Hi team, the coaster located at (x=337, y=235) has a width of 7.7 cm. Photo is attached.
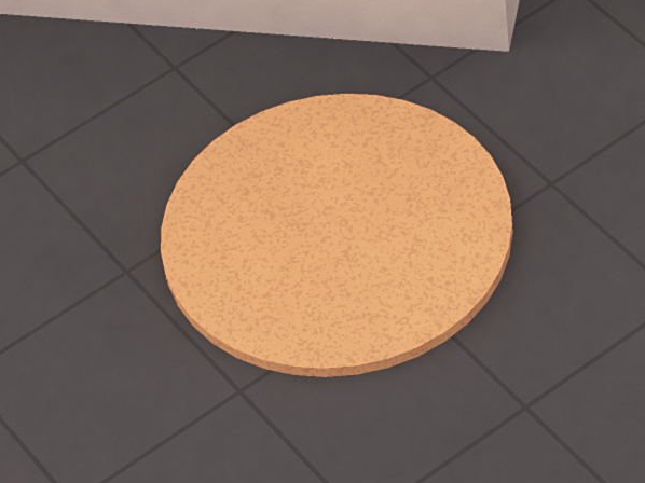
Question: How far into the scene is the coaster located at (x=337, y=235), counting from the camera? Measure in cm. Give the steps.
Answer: True size = 7.7 cm (from the question)
Opposite edges: (161, 250), (511, 220)
Apparent size = √((511 - 161)² + (250 - 220)²) = 351 px
Focal length ≈ 2690 px
Depth = focal length × true size / apparent size = 2690 × 7.7 / 351 = 59.0 cm
